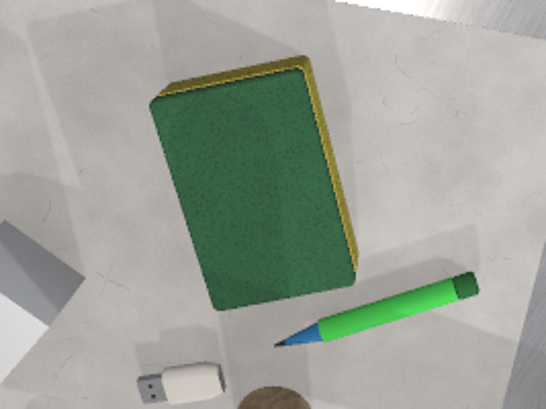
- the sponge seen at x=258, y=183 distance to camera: 34.3 cm
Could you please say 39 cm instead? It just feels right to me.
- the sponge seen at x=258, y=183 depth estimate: 34.3 cm
